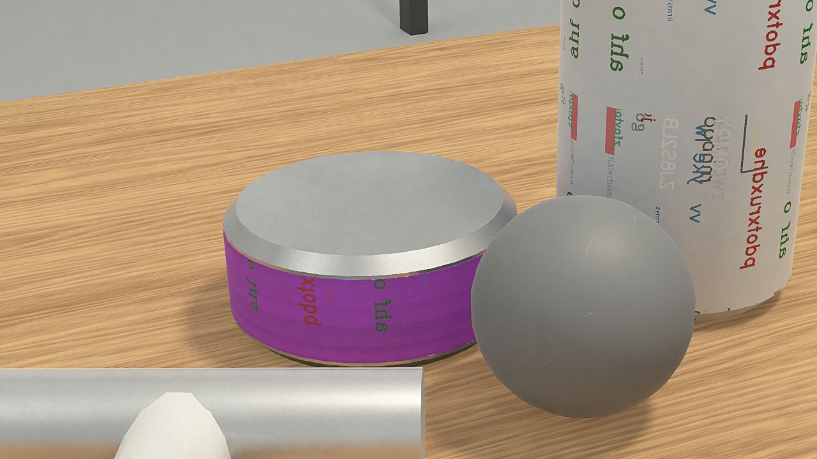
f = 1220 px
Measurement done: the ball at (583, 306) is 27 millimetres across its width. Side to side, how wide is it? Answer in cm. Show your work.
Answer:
Real span = 2.7 cm, as given
So the width is 2.7 cm.
